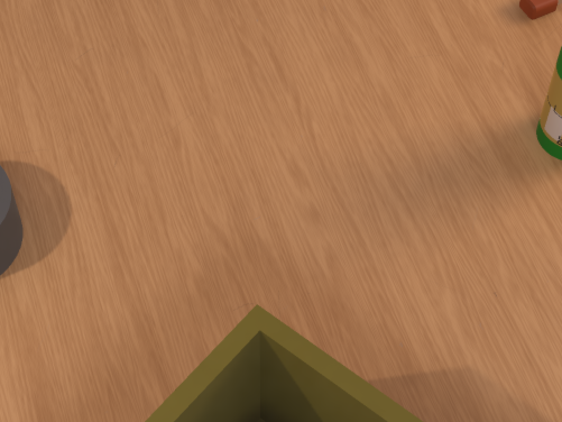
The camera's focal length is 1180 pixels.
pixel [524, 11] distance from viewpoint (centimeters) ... 99.8
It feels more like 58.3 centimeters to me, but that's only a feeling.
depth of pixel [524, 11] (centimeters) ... 99.8
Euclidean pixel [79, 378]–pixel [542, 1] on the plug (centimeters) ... 49.6
